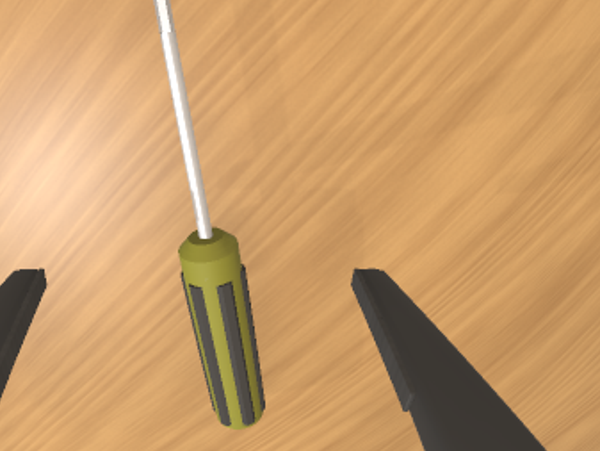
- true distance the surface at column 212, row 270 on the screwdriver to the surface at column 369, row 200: 45 millimeters
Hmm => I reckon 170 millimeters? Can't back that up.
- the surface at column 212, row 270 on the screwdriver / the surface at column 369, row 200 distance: 45 millimeters
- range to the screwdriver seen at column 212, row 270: 112 millimeters
